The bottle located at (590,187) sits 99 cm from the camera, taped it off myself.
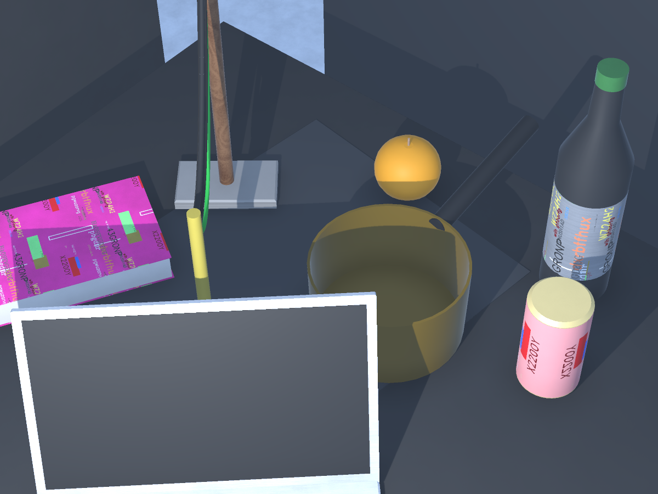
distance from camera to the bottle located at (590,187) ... 99 cm
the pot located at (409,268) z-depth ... 111 cm
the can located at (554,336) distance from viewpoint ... 97 cm
